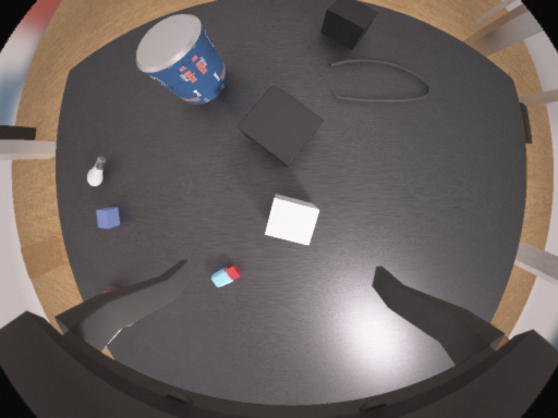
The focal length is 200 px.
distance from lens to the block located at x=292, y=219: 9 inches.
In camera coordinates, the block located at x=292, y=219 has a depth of 9 inches.
